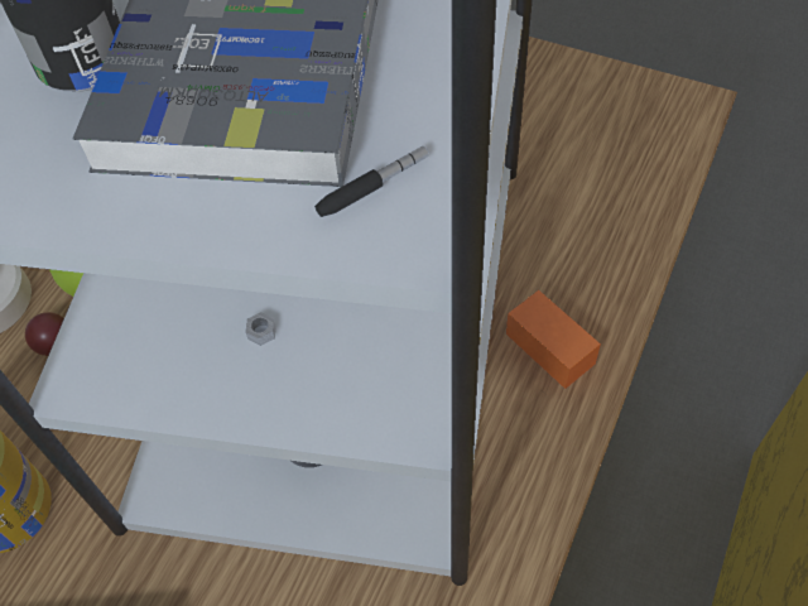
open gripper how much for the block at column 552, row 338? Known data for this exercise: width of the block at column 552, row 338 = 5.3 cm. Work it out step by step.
Real size = 5.3 cm (from the question)
Answer: 5.3 cm
